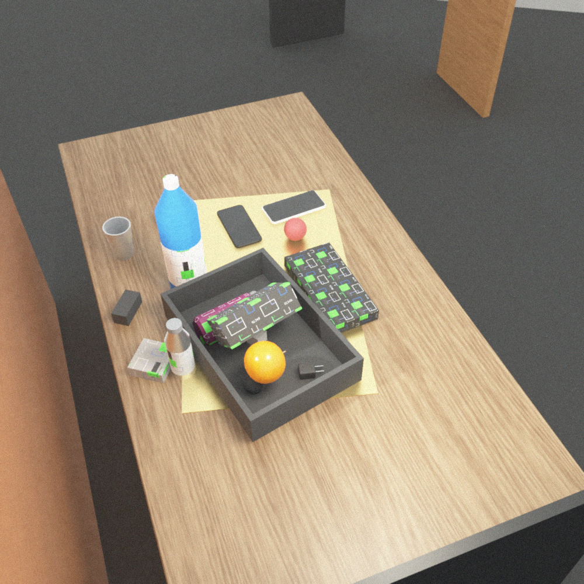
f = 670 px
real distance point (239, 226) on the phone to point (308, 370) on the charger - 0.5 m
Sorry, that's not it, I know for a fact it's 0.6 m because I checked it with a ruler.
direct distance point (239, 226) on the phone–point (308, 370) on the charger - 0.6 m
